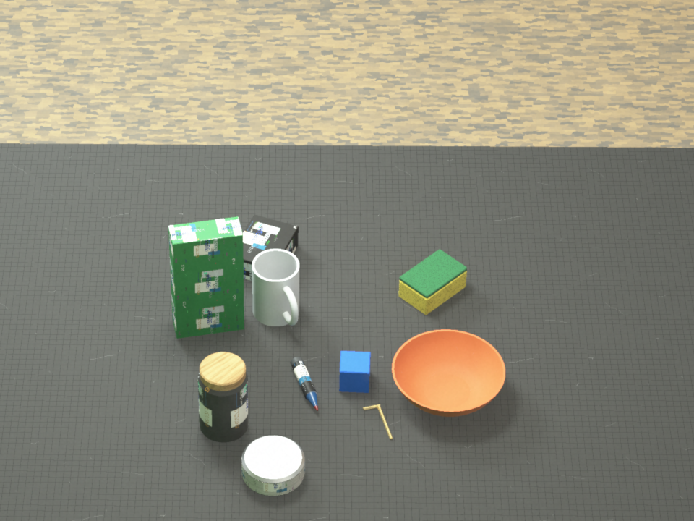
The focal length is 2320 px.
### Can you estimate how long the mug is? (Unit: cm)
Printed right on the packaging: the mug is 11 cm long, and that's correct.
11 cm

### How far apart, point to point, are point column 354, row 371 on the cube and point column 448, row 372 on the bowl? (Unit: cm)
14 cm

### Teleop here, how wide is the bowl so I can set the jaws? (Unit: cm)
16 cm

